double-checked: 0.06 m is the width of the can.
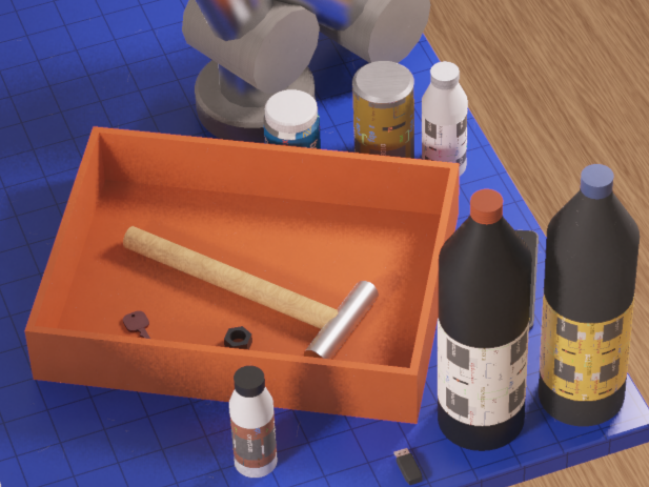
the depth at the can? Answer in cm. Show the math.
Physical span ≈ 6.0 cm, as given
Edges: (353, 109), (413, 109)
Span in pixels = 413 − 353 = 60 px
Focal length ≈ 2550 px
Distance = focal length × physical span / span in pixels = 2550 × 6.0 / 60 = 255.0 cm
